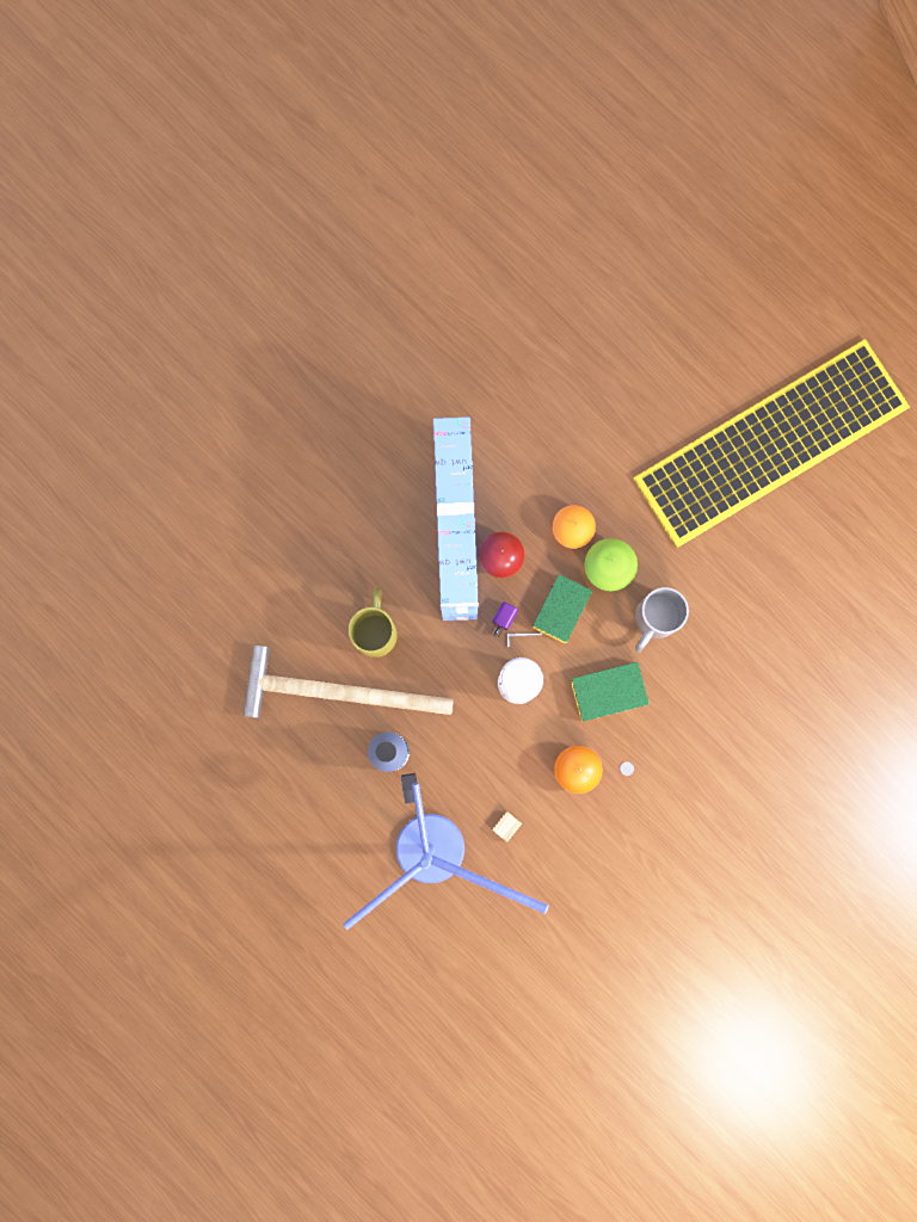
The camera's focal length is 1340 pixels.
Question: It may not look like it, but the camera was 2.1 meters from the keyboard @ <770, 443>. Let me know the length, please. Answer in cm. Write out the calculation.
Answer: Depth = 210.0 cm (as stated)
Edge pixels: (654, 512), (886, 373)
Size in pixels = sqrt((886 - 654)^2 + (512 - 373)^2) = 270 px
True size = depth * size in pixels / focal length = 210.0 * 270 / 1340 = 42.3 cm
